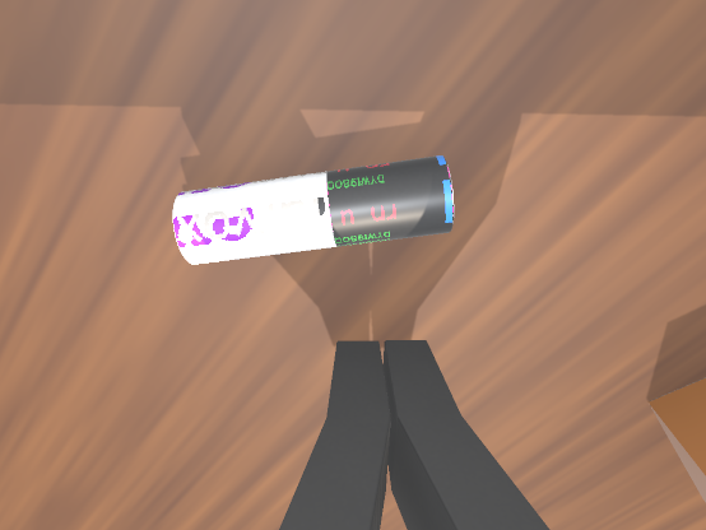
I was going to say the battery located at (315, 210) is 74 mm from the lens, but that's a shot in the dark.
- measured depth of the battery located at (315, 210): 80 mm
